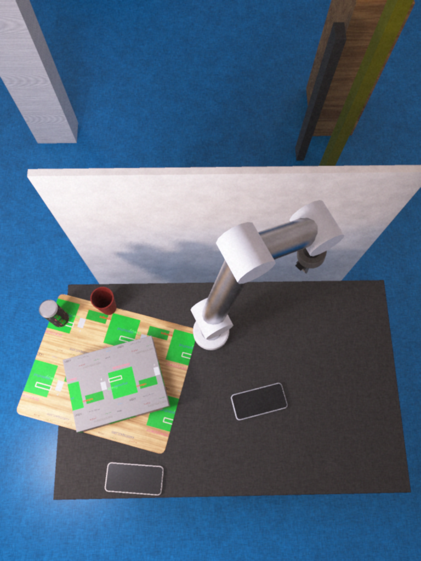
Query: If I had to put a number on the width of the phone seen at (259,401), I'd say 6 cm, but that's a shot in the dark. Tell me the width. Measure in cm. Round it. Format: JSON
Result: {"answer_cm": 7}
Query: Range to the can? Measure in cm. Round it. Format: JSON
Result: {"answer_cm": 143}
